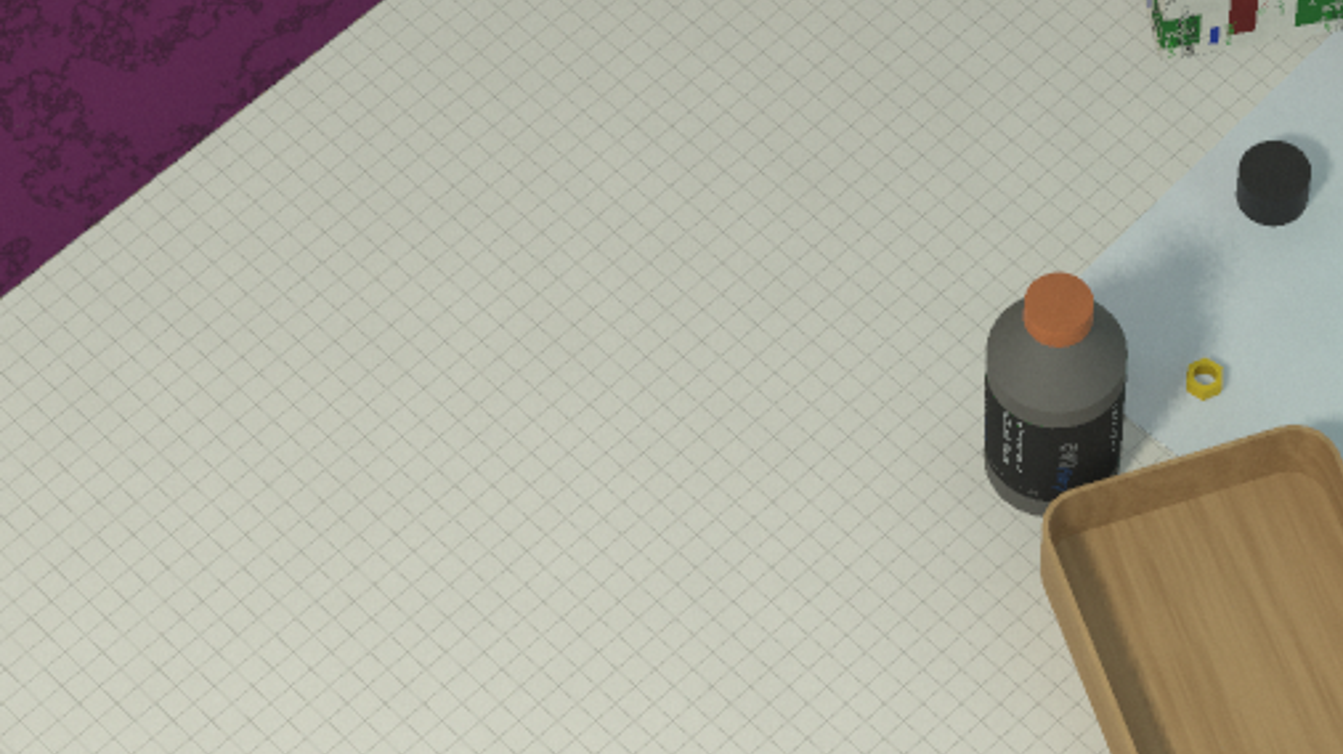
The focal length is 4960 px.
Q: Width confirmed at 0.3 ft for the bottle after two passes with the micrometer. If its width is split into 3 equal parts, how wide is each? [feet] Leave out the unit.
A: 0.1
